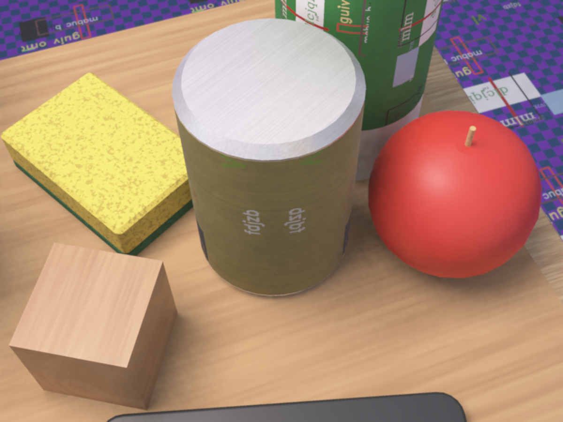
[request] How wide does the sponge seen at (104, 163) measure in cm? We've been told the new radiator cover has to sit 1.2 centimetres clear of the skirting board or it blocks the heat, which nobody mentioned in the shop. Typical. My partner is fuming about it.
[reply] about 6 centimetres
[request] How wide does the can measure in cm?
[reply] about 7 centimetres
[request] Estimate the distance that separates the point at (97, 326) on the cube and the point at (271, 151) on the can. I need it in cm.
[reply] about 10 centimetres
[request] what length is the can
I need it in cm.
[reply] about 12 centimetres
